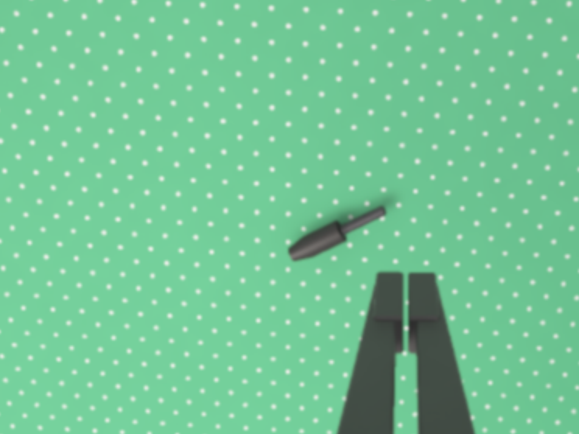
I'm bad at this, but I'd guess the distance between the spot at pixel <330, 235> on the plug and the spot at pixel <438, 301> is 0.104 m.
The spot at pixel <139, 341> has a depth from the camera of 0.32 m.
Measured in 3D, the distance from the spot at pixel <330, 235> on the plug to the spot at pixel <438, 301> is 0.138 m.
